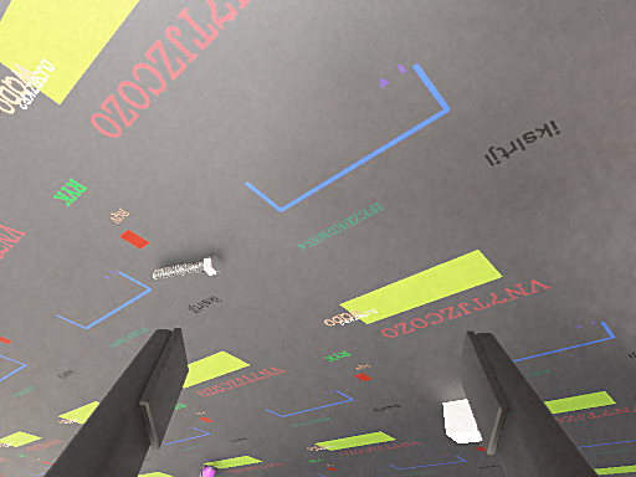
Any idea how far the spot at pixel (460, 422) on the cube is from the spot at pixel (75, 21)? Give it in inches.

13.7

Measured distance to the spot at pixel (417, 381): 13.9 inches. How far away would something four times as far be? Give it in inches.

55.6

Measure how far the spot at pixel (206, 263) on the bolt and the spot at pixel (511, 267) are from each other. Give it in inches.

6.6

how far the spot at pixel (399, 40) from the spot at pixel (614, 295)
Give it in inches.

7.7

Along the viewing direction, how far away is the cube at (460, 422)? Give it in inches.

14.3

